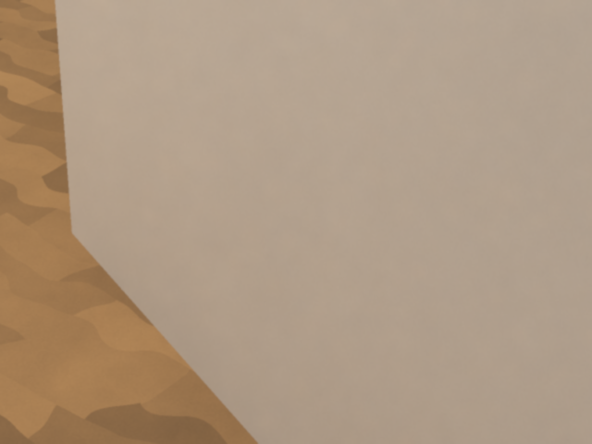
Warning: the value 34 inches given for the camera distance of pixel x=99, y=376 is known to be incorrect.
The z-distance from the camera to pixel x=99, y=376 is 15.3 inches.
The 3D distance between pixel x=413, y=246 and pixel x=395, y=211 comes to 0.4 inches.
